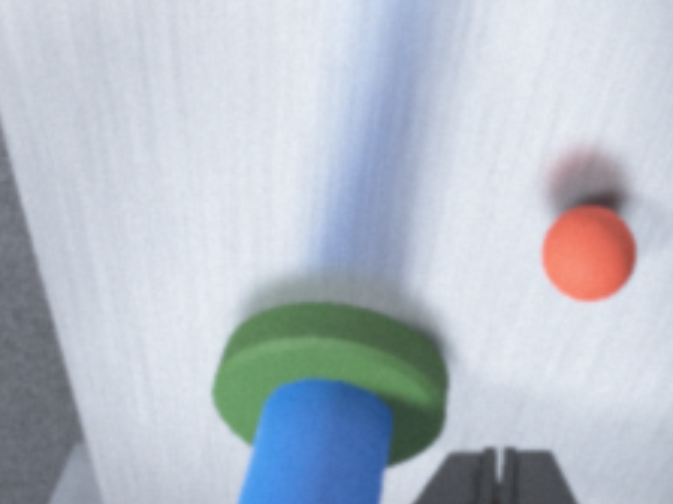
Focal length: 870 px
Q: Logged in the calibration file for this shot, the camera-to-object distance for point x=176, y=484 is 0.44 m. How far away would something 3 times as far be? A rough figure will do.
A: That comes to 1.32 m.
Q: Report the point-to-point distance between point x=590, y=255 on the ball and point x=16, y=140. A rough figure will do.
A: 0.18 m
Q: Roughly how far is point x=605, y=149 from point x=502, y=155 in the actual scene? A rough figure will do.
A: Straight line: 0.03 m.
